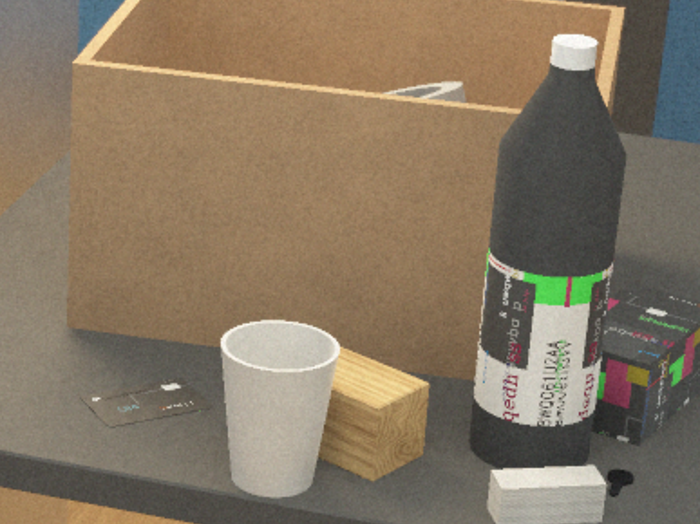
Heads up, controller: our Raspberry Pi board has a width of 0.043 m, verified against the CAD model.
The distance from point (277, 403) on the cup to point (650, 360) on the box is 0.3 m.
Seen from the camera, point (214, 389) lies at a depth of 1.8 m.
